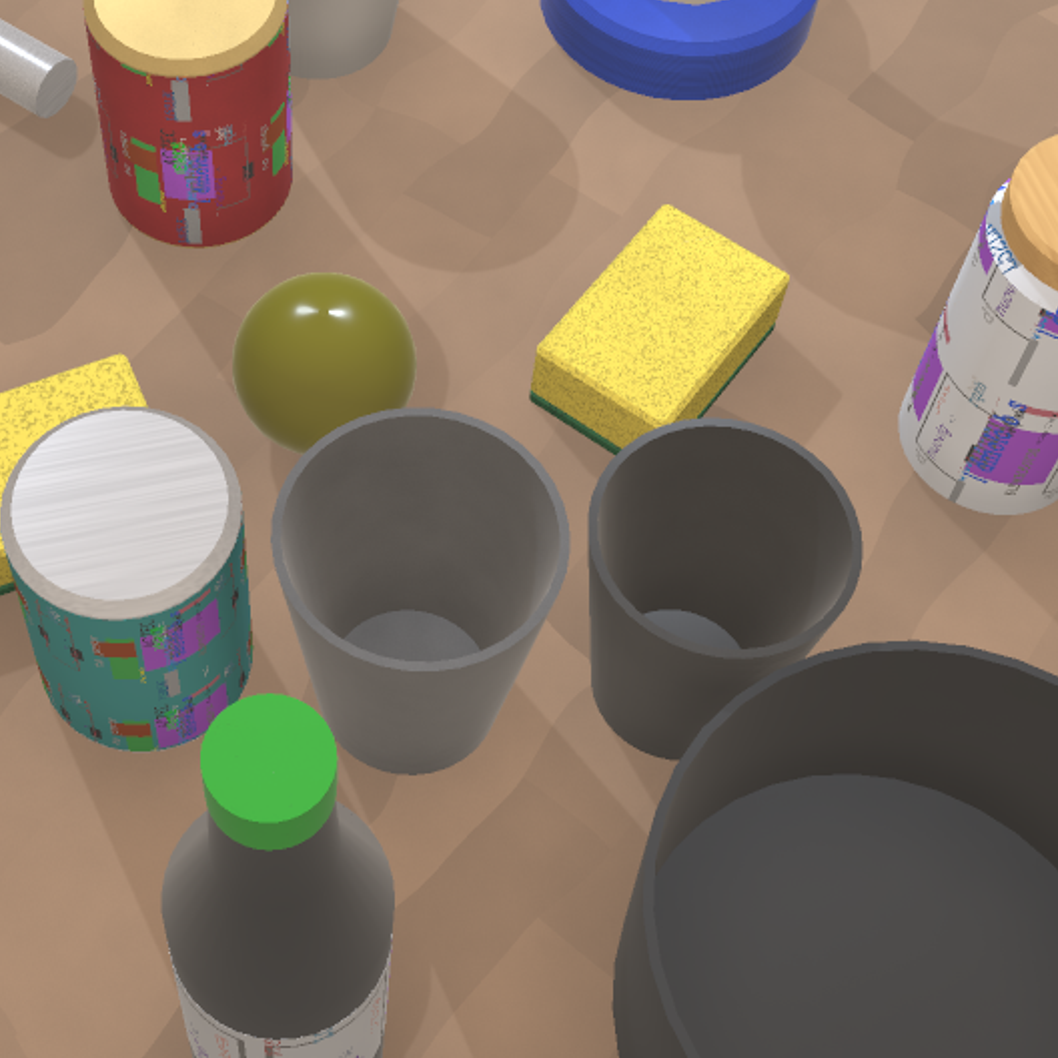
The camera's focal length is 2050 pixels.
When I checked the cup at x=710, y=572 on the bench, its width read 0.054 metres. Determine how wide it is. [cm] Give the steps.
Physical size ≈ 5.4 cm, as given
Answer: 5.4 cm
